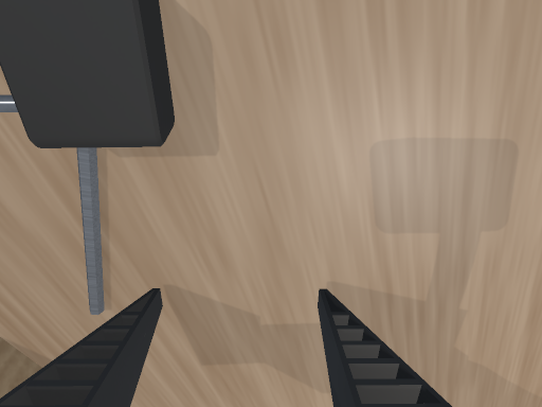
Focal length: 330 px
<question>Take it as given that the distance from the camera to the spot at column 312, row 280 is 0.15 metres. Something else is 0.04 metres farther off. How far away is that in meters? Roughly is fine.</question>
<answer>0.19 metres</answer>
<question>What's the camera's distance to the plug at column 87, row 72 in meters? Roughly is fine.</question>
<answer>0.08 metres</answer>
